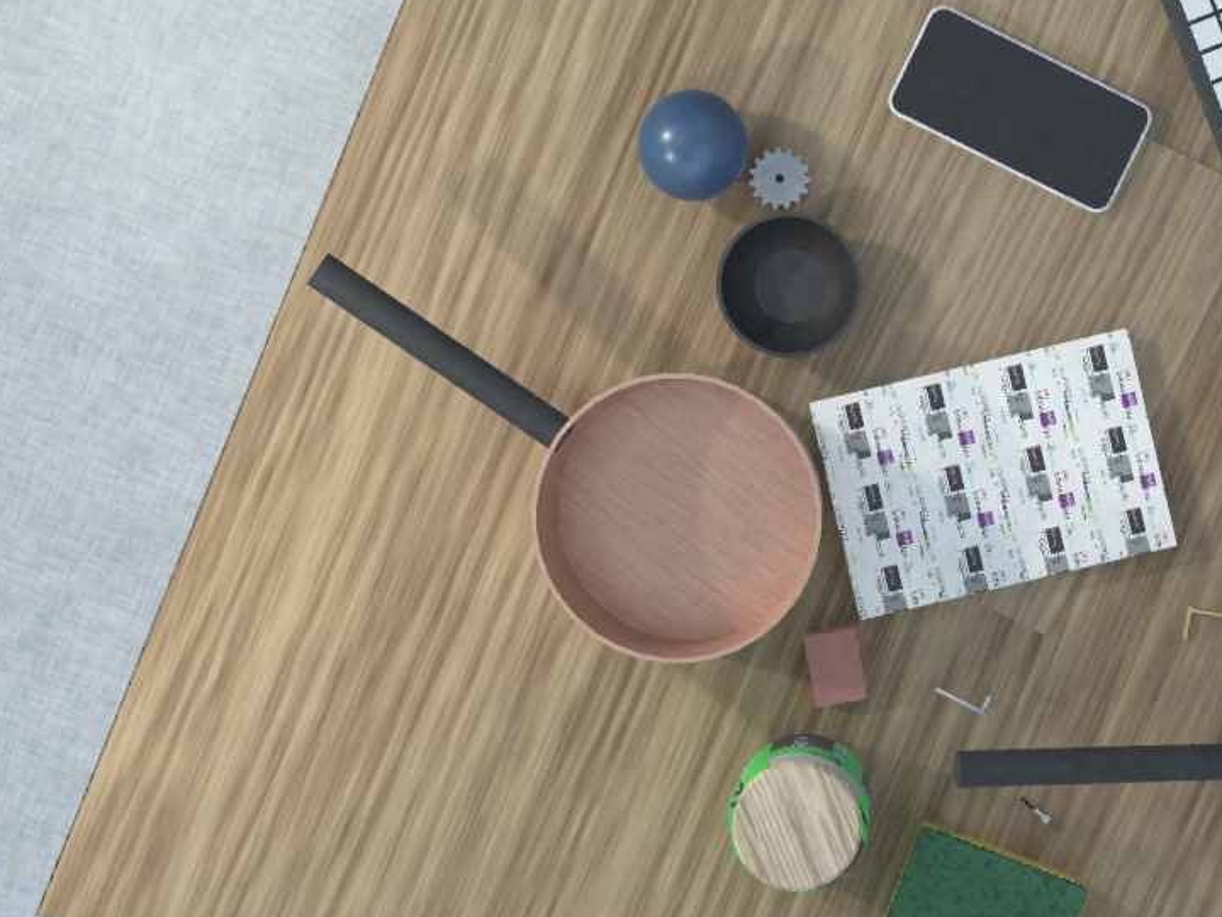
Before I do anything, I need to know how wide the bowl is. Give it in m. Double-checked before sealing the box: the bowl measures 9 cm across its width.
0.09

